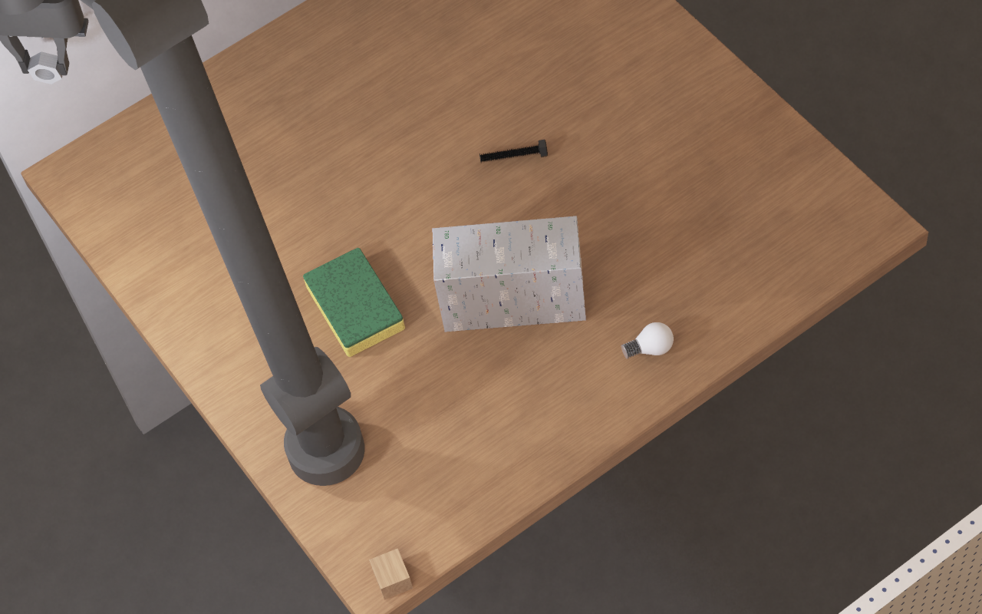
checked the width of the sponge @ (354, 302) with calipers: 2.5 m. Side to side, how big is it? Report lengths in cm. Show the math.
2.5 m can't be right, so I'll go by the picture.
Depth ~ 211.6 cm
Edge pixels: (325, 318), (382, 284)
Size in the image = sqrt((382 - 325)**2 + (318 - 284)**2) = 66 px
Focal length ~ 1950 px
True size = depth * size in the image / focal length = 211.6 * 66 / 1950 = 7.2 cm
